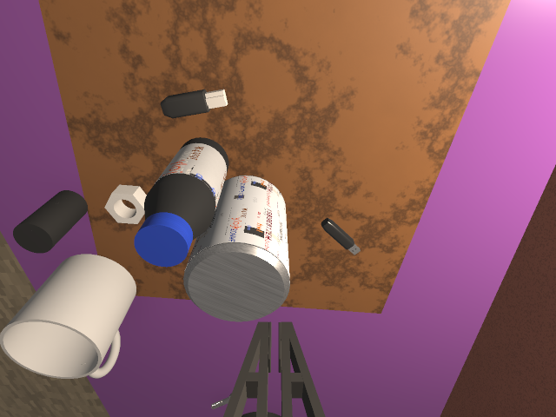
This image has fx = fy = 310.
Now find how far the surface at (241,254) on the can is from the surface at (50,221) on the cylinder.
18 cm.
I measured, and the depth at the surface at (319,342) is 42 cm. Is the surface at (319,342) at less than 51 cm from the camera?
Yes.
